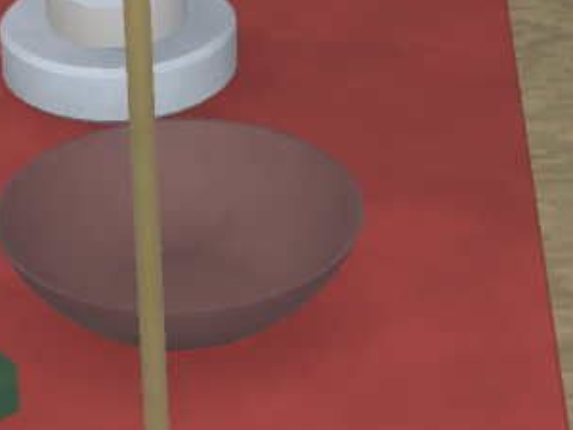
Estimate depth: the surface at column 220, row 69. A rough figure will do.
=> 1.24 m
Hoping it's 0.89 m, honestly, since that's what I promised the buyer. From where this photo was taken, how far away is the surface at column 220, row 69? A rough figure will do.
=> 1.24 m
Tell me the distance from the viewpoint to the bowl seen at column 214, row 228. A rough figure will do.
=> 1.1 m
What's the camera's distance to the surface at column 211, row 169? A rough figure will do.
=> 1.11 m
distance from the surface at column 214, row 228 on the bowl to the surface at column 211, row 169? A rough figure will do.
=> 0.03 m
